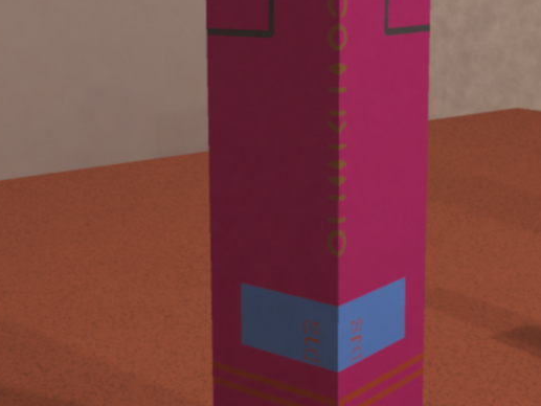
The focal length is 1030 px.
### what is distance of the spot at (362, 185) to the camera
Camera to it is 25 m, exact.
Roughly 24.9 cm. The 25 m figure must have the wrong number or unit.

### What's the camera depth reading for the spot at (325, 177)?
Approx. 24.3 cm.

